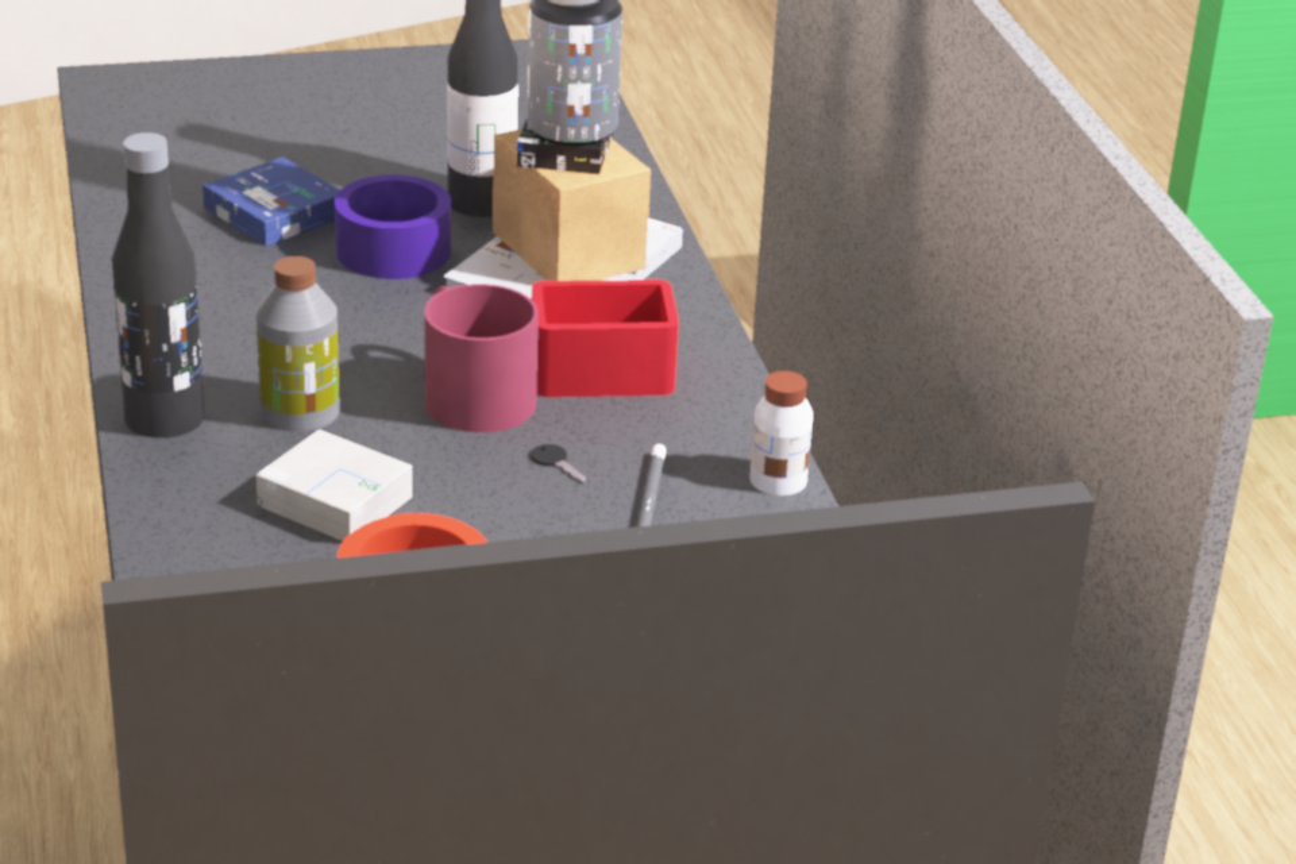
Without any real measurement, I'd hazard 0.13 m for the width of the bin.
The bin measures 0.11 m across.
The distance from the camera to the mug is 1.91 m.
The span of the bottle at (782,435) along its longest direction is 0.09 m.
